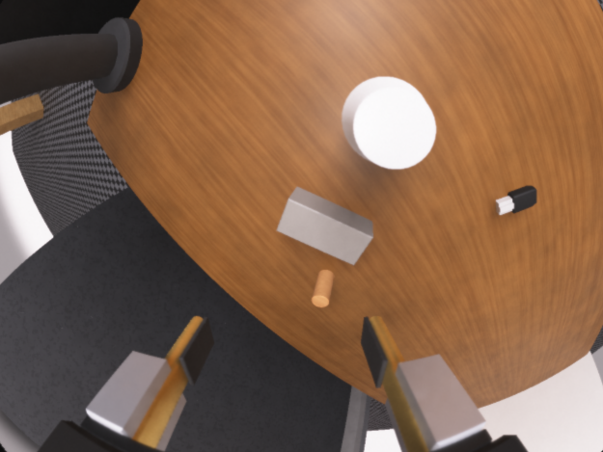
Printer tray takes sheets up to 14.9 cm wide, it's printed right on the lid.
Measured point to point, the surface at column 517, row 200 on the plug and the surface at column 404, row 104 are 16.3 cm apart.
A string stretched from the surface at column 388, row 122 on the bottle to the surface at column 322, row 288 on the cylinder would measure 16.8 cm.
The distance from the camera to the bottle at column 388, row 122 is 7.2 cm.
